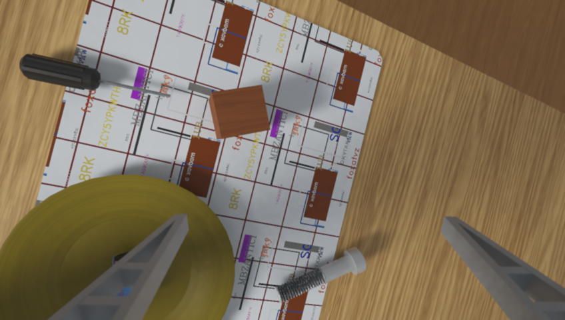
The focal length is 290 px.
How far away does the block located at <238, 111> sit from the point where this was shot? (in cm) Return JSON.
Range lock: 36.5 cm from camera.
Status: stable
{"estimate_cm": 36.5}
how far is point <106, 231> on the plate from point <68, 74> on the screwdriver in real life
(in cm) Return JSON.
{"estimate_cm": 20.2}
